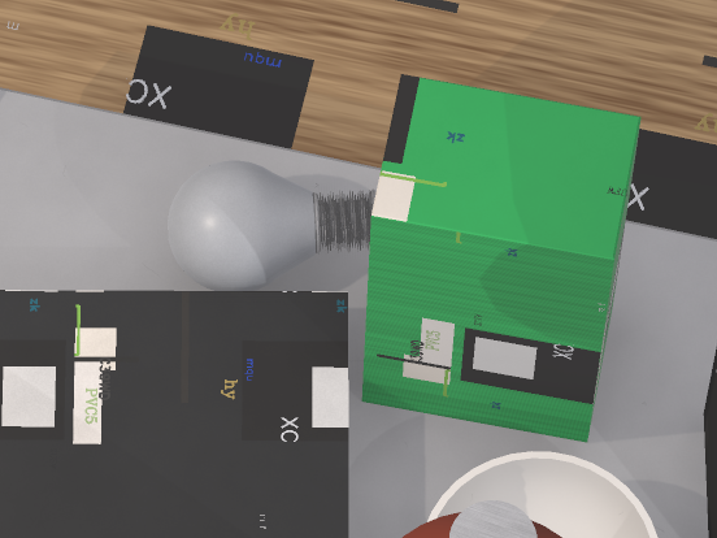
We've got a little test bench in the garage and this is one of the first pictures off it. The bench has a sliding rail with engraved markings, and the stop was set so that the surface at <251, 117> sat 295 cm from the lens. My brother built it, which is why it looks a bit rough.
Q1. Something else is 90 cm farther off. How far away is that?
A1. That comes to 385 cm.

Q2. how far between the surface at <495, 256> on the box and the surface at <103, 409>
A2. 20 cm

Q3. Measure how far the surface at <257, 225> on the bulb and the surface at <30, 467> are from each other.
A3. It comes to 13 cm.

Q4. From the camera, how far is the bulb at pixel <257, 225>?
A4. The camera is 213 cm from the bulb at pixel <257, 225>.

